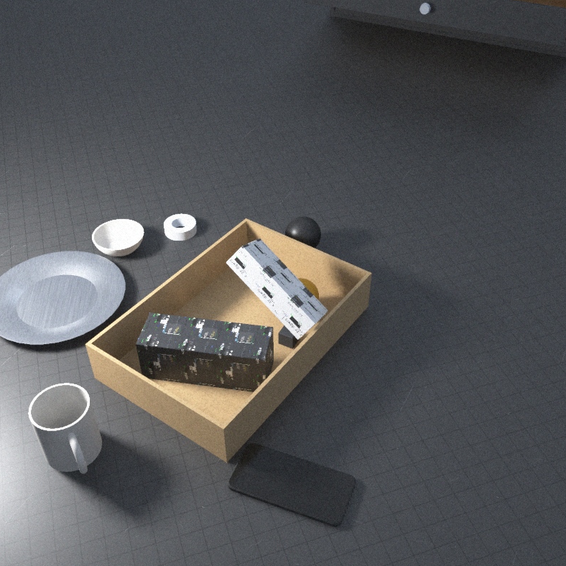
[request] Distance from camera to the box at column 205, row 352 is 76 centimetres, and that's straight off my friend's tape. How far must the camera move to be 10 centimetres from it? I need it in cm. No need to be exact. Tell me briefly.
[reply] That would be 66 centimetres.
